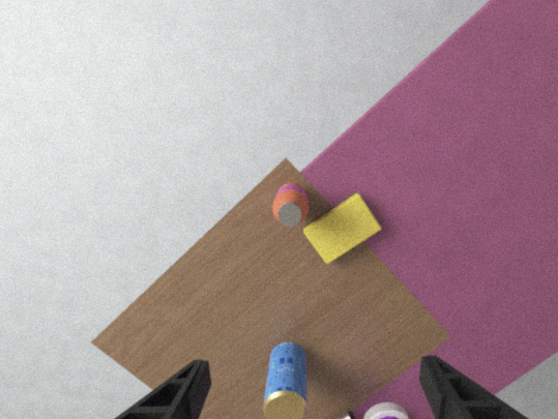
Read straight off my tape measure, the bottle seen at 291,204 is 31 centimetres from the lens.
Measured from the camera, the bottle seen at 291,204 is 31 centimetres away.
